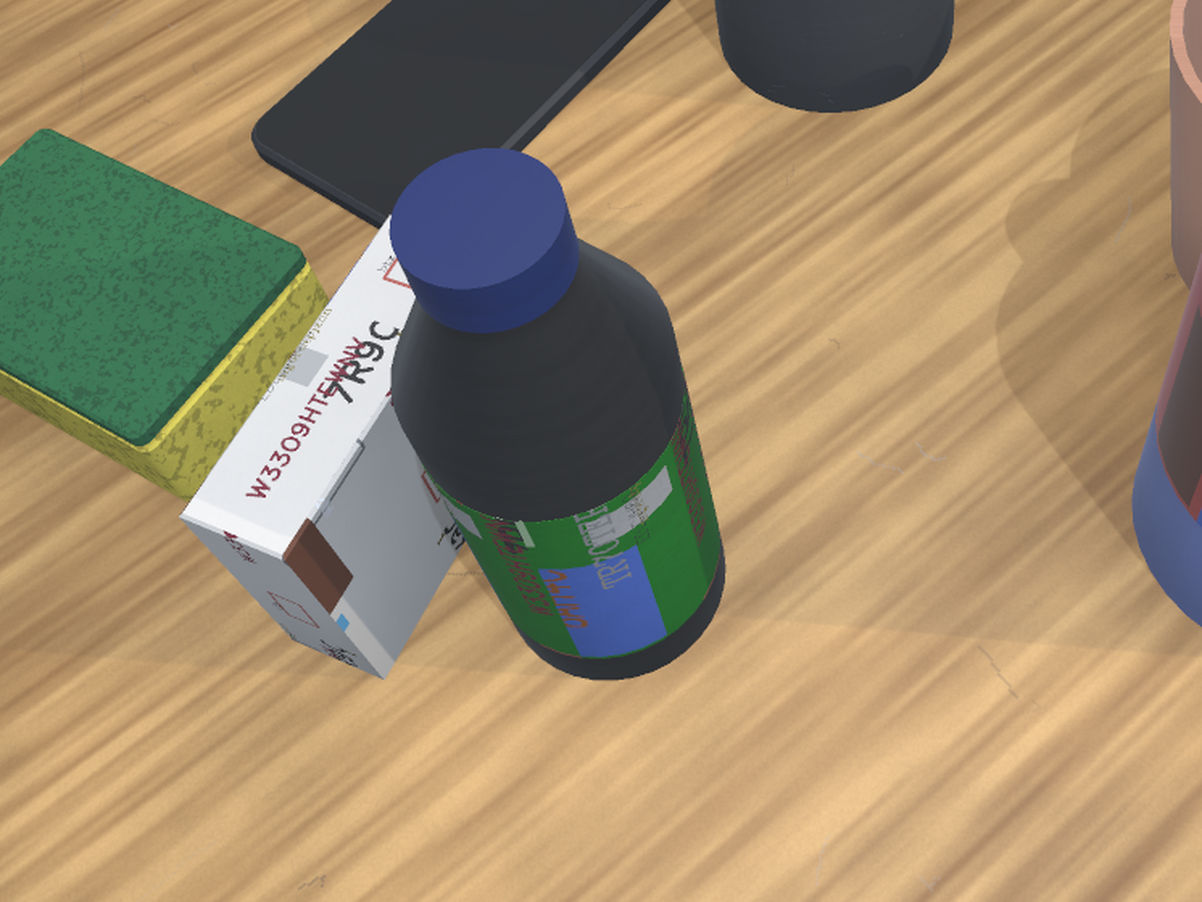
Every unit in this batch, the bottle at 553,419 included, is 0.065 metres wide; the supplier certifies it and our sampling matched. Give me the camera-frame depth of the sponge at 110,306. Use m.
approx. 0.469m
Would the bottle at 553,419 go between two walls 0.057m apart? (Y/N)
N
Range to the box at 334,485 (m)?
approx. 0.376m
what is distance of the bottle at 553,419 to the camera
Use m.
approx. 0.318m
